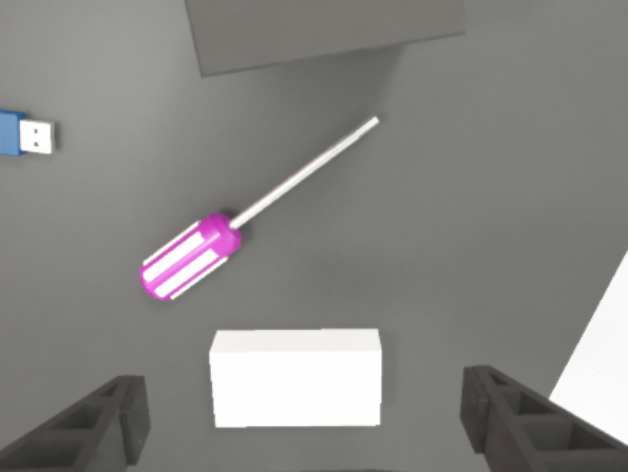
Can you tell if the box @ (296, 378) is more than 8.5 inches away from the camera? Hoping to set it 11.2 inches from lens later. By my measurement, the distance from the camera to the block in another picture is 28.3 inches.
yes
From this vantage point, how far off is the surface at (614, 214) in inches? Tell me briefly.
Seen from the camera, the surface at (614, 214) lies at a depth of 9.9 inches.
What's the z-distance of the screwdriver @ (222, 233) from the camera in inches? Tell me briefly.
The screwdriver @ (222, 233) sits 9.4 inches from the camera.
